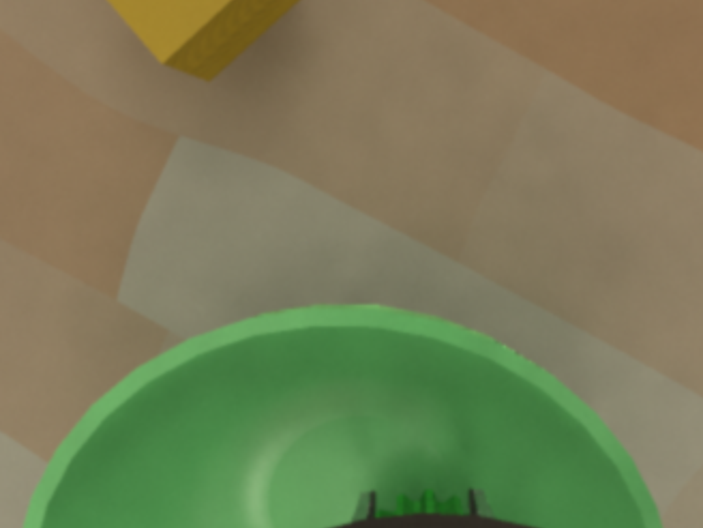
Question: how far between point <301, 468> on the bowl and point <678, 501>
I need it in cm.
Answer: Around 9.8 centimeters

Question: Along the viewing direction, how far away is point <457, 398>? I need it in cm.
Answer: Around 14.6 centimeters

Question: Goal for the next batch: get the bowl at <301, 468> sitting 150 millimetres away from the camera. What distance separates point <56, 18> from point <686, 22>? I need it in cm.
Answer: Around 13.9 centimeters

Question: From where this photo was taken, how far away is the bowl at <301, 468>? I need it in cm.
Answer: Around 15.8 centimeters

